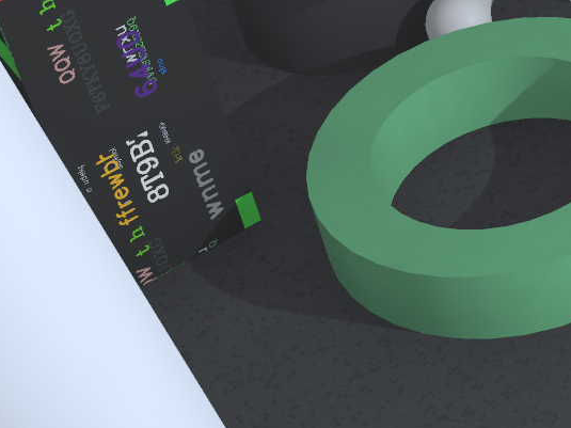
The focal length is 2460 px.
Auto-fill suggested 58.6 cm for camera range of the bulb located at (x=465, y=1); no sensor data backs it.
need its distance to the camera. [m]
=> 0.768 metres
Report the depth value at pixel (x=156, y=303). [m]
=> 0.728 metres
